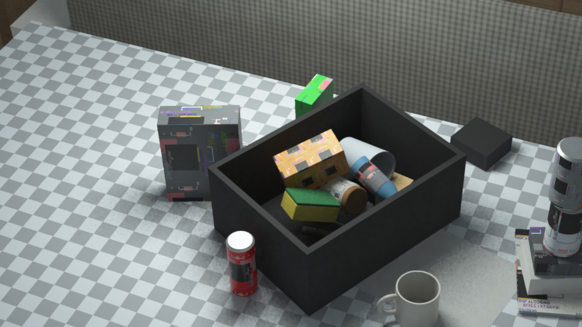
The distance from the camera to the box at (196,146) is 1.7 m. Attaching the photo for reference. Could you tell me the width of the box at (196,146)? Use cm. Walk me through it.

Depth = 170.0 cm (from the question)
Endpoints: (161, 154), (233, 152)
Size in the image = √((233 − 161)² + (154 − 152)²) = 72 px
Focal length ≈ 1050 px
Physical size = depth × size in the image / focal length = 170.0 × 72 / 1050 = 11.7 cm
